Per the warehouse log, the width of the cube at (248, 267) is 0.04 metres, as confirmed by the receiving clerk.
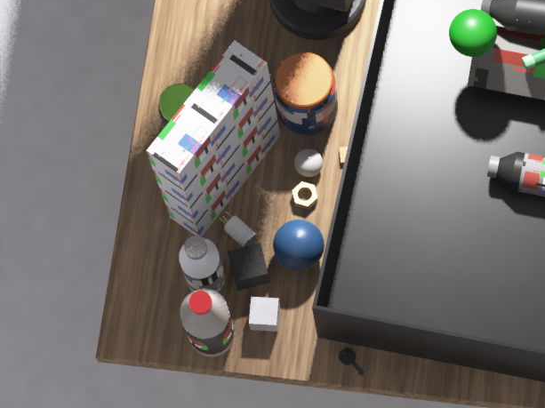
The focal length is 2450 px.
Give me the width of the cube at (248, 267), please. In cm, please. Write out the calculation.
Real size ≈ 4.0 cm (given)
There's nothing to calculate: the width is 4.0 cm.
